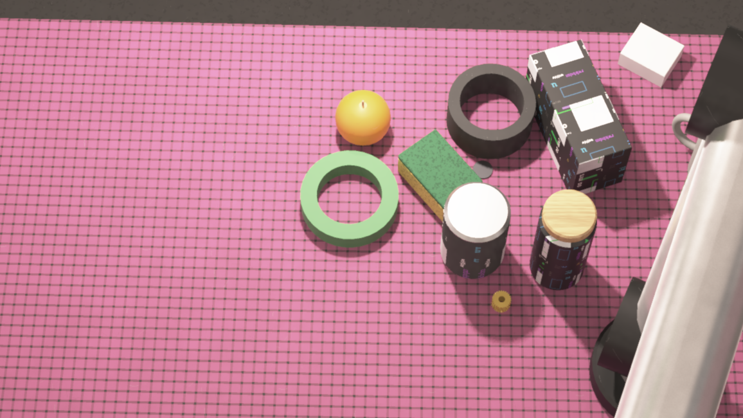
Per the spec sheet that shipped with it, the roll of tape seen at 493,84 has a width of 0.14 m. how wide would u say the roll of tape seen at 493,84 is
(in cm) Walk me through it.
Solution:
Physical size = 14.0 cm, as given
Answer: 14.0 cm
